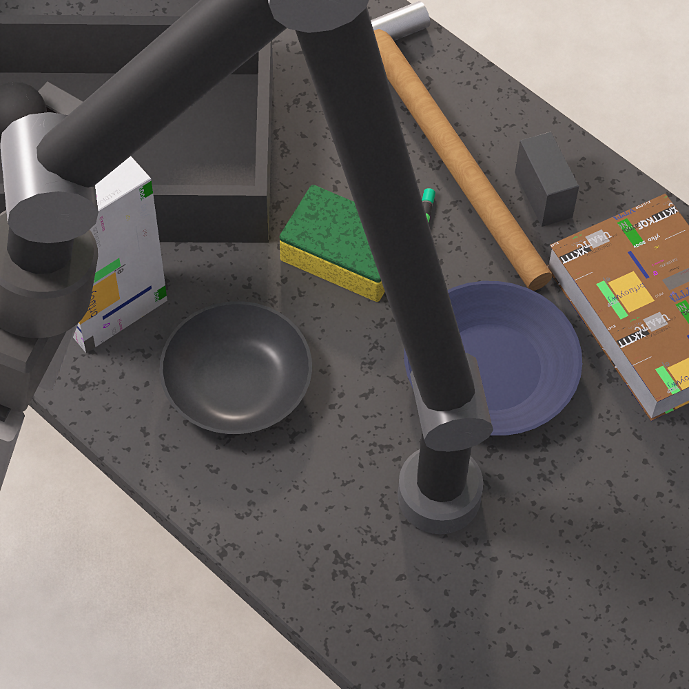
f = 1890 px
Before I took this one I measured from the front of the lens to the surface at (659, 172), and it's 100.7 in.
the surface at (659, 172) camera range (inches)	100.7
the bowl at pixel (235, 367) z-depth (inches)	64.4
